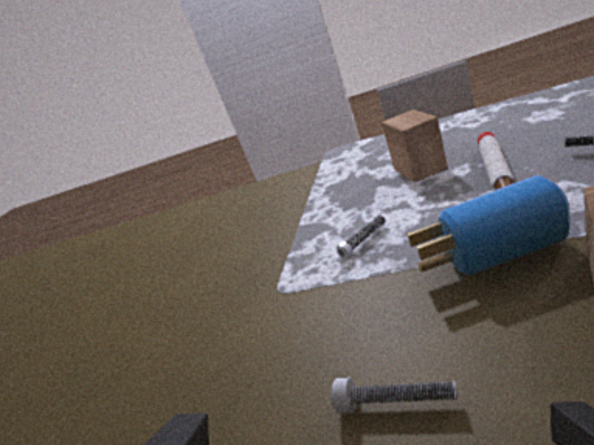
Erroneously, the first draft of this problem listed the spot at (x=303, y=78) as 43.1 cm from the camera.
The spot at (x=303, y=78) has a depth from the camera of 146.9 cm.
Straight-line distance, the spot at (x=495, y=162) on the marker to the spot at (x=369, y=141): 16.1 cm.
